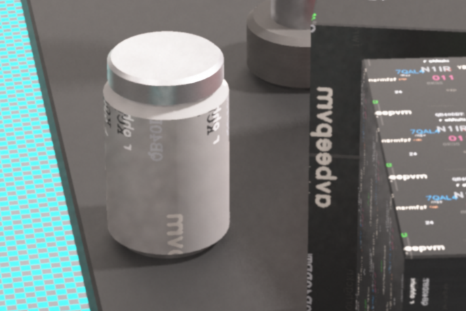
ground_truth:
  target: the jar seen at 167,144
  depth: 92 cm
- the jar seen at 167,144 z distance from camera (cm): 92
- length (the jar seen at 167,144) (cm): 9
